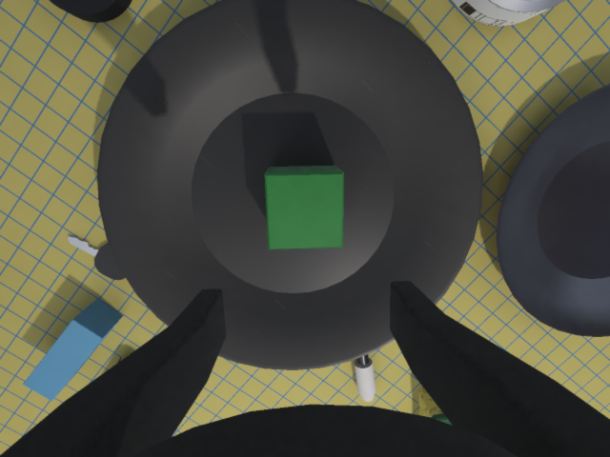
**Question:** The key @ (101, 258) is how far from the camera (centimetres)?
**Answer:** Depth: 25.4 cm.

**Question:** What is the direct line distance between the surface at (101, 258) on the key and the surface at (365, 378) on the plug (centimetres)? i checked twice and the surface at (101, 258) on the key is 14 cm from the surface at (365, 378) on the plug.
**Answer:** Straight line: 14 cm.

